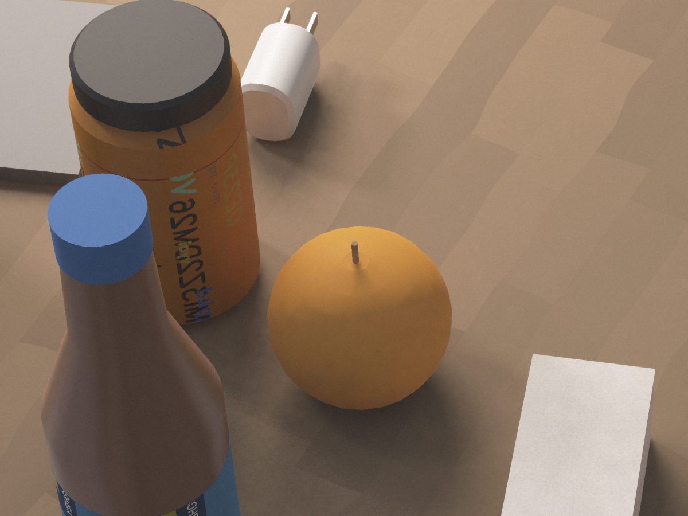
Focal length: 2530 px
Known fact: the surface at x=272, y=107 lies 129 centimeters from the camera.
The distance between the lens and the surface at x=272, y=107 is 129 centimeters.
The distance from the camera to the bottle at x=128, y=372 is 94 centimeters.
